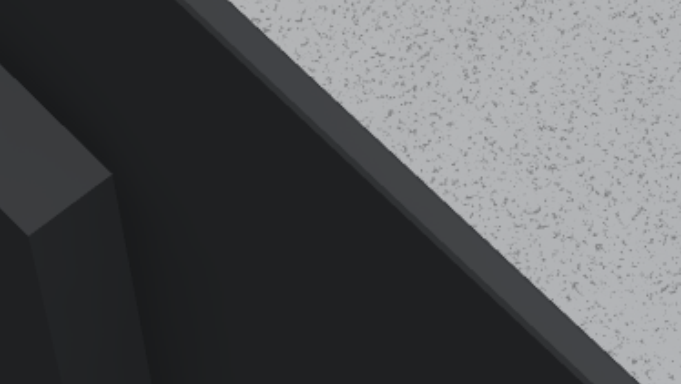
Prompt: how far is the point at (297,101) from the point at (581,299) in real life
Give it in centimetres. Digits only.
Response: 43.2

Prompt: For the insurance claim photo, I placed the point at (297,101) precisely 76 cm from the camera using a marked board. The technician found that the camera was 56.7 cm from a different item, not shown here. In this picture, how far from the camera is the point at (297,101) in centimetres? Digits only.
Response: 76

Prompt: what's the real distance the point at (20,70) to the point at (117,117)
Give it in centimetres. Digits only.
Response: 4.7

